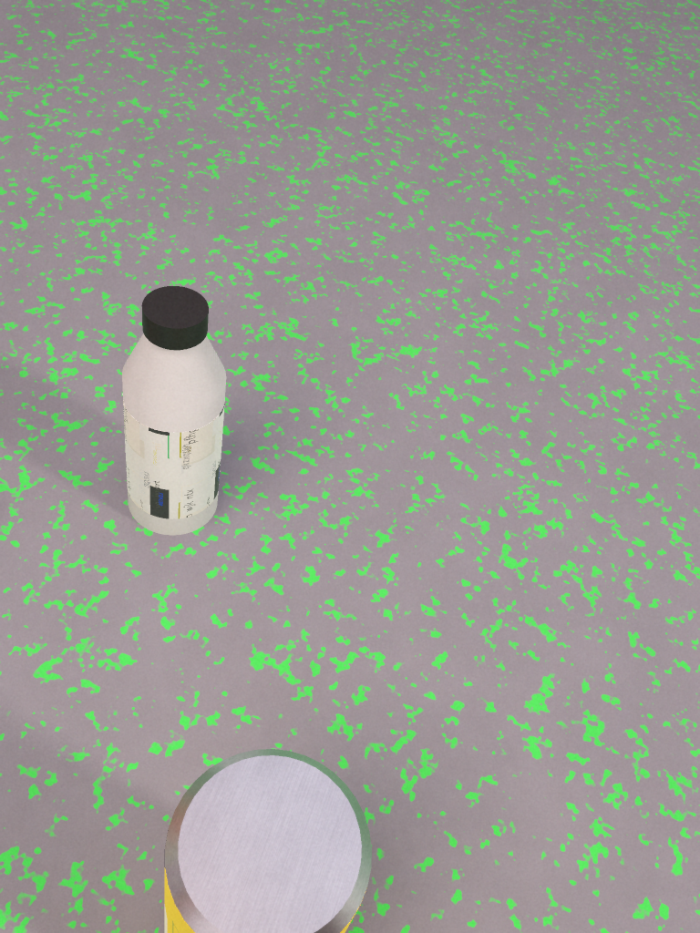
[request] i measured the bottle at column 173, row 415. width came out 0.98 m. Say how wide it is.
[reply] About 0.048 m, going by the photo. Is 0.98 m a typo?
